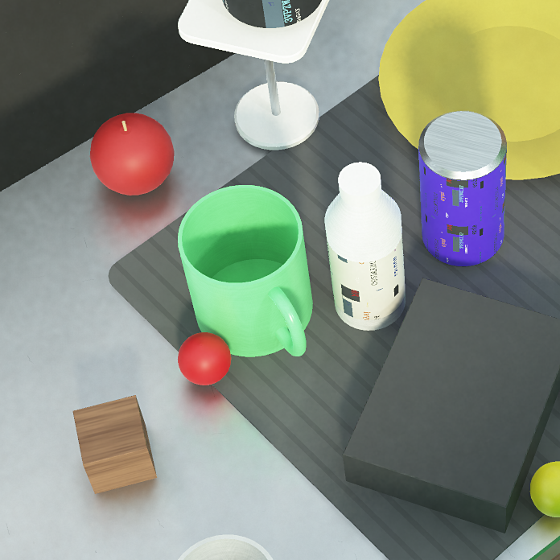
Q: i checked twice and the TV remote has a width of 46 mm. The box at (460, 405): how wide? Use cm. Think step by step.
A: Depth: about 119.8 cm
Opposite edges: (380, 371), (542, 433)
Span in pixels = sqrt((542 - 380)^2 + (433 - 371)^2) = 173 px
Focal length: about 1650 px
Real span = depth * span in pixels / focal length = 119.8 * 173 / 1650 = 12.6 cm
